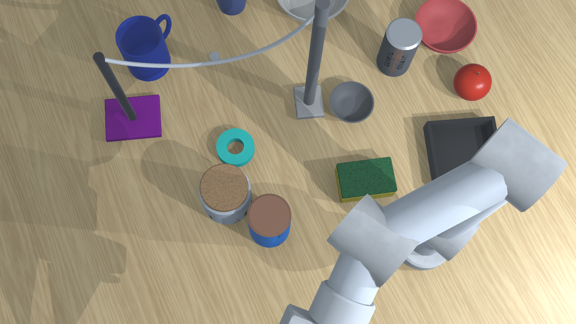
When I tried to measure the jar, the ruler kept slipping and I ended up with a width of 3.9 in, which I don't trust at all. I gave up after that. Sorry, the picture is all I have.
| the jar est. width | 3.4 in |
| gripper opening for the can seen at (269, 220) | 2.8 in |
